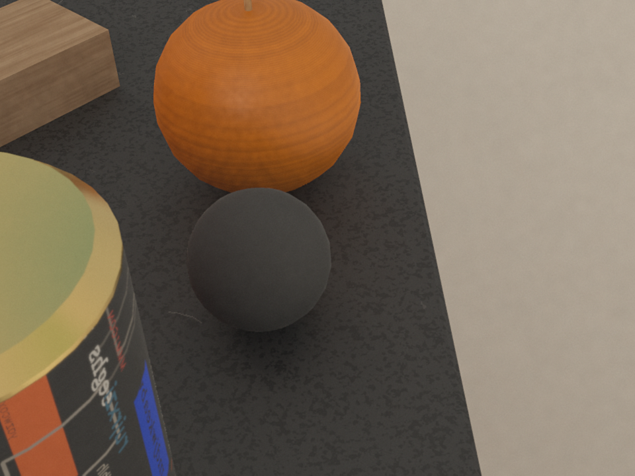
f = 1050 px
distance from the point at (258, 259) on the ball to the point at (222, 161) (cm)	5.9
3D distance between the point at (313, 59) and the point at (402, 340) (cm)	9.4
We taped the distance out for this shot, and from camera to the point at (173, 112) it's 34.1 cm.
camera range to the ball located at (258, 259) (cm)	29.2
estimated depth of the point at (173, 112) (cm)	34.1
